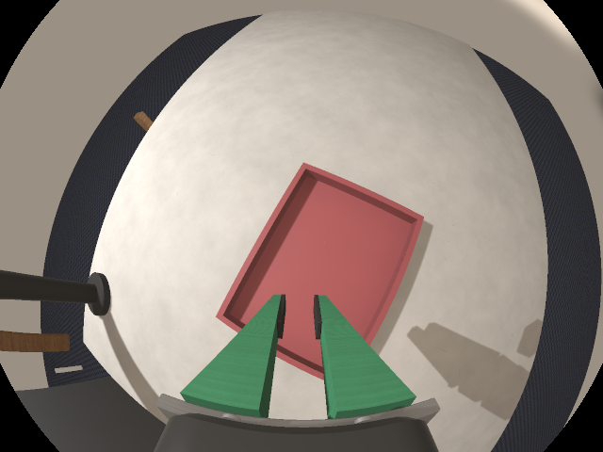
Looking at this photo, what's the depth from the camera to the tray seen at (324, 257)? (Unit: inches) 9.6
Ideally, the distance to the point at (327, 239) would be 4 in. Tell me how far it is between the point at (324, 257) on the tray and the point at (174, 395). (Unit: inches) 13
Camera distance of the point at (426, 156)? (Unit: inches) 10.8
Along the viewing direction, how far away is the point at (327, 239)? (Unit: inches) 9.9
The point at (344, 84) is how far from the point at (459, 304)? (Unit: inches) 17
